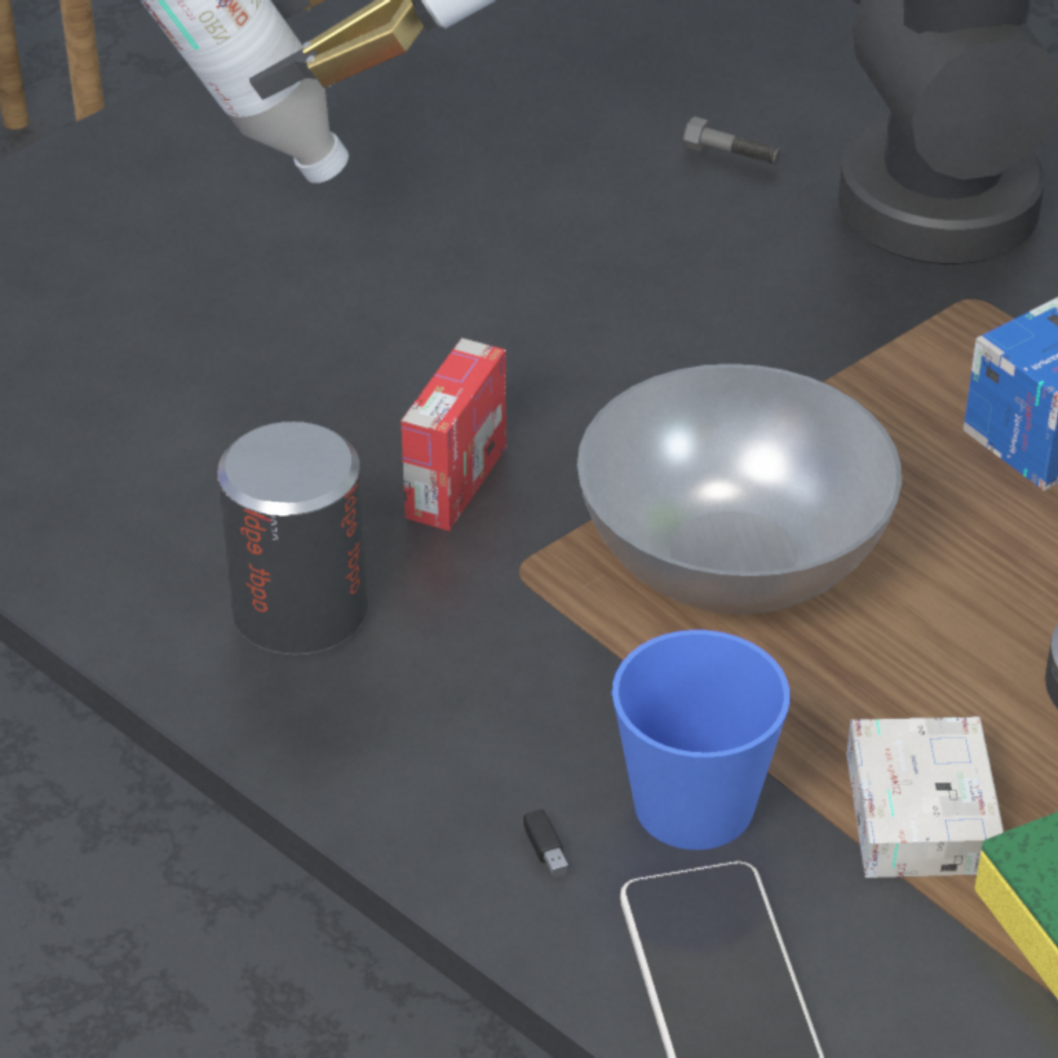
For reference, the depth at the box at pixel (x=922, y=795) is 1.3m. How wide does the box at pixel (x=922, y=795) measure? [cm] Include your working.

Depth ≈ 130.0 cm (your figure)
Edge pixels: (854, 799), (995, 794)
Size in the image = √((995 - 854)² + (799 - 794)²) = 141 px
Focal length ≈ 2630 px
True size = depth · size in the image / focal length = 130.0 · 141 / 2630 = 7.0 cm
